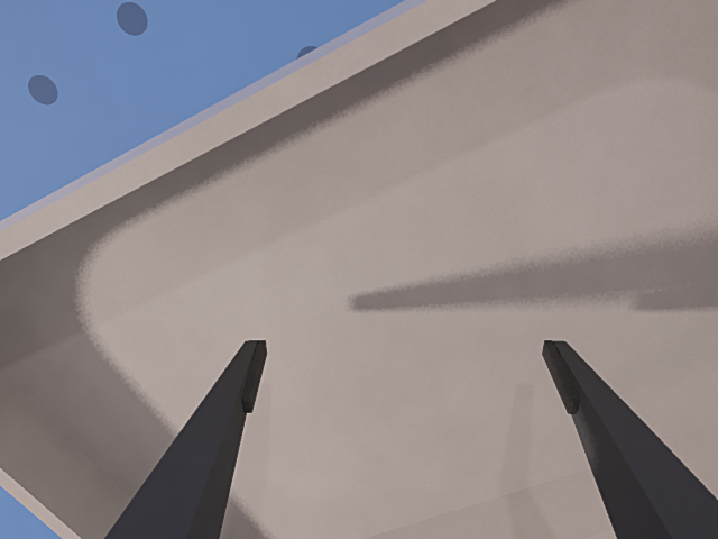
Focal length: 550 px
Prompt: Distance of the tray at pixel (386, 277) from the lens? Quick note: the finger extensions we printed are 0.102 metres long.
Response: 0.162 metres

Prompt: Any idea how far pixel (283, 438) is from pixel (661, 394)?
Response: 0.129 metres

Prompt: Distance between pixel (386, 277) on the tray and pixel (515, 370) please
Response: 0.055 metres

